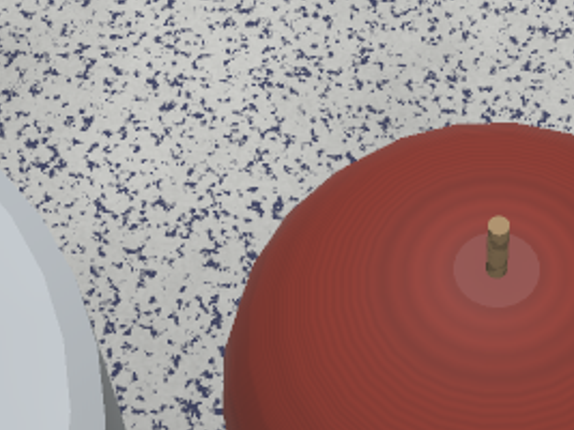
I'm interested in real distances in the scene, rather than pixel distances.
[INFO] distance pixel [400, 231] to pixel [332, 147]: 8.4cm
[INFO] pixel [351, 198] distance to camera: 24.2cm
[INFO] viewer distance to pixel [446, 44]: 32.7cm
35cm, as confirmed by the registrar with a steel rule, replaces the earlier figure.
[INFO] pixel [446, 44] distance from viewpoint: 35cm
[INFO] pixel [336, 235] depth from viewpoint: 25.6cm
